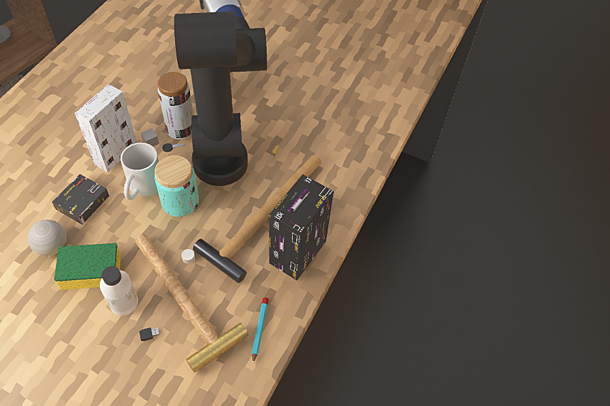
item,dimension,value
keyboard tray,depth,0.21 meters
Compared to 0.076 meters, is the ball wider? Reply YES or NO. NO.
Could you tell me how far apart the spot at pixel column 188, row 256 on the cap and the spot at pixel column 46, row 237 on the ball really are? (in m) The spot at pixel column 188, row 256 on the cap and the spot at pixel column 46, row 237 on the ball are 0.257 meters apart.
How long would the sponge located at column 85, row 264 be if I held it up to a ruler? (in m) The overall length of the sponge located at column 85, row 264 works out to 0.112 meters.
